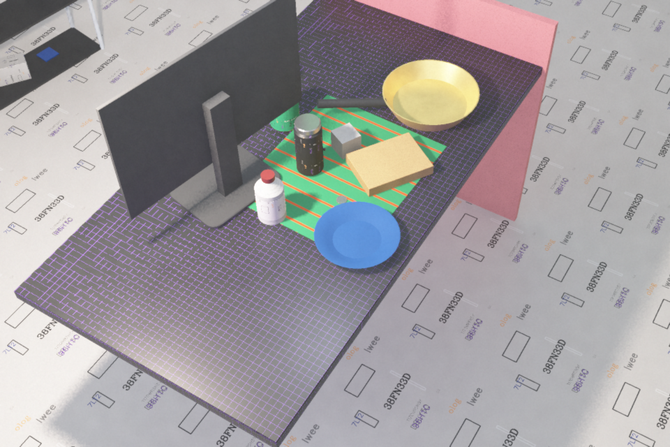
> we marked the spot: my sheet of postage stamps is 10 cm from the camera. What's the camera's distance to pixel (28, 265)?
271 cm
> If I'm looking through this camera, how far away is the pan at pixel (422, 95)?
224 cm
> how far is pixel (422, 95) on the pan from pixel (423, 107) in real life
5 cm
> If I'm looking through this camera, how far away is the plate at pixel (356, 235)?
195 cm
